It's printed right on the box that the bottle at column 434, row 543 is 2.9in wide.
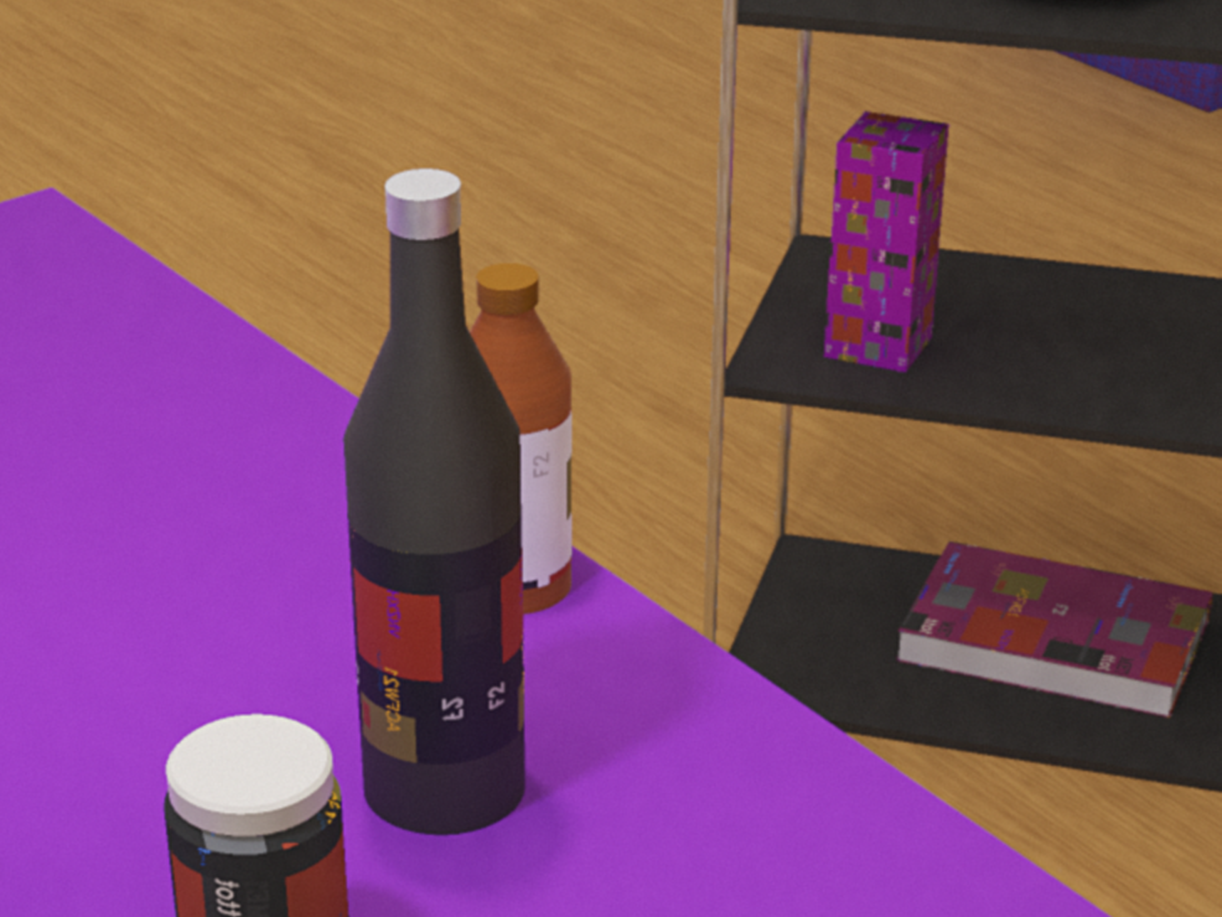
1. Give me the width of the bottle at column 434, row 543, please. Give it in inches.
2.9in
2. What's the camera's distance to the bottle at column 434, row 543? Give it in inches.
Approximately 44.8in
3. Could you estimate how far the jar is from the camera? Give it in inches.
Approximately 42.1in
